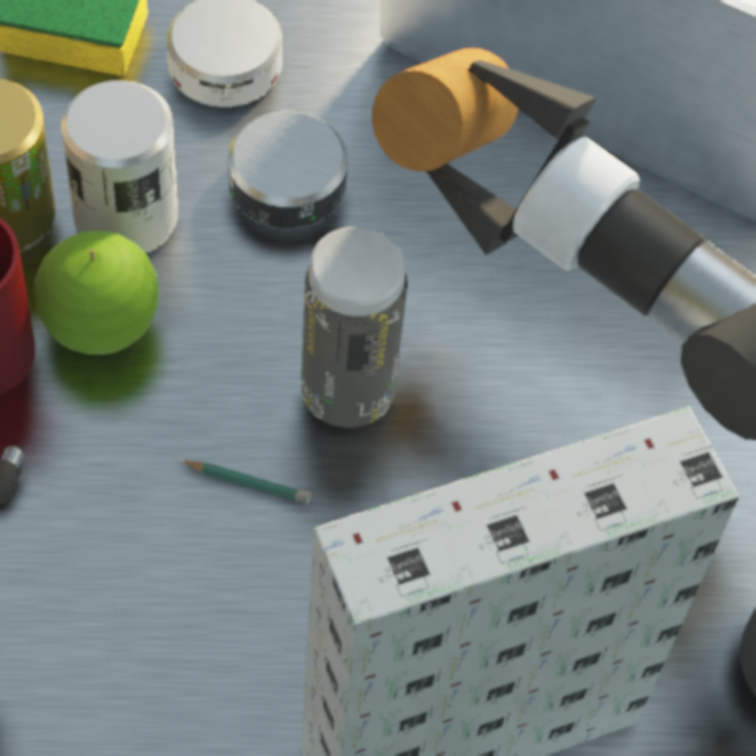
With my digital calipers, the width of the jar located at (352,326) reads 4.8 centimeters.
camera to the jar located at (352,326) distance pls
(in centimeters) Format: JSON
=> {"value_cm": 91.9}
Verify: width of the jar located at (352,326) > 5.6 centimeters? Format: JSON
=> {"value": false}
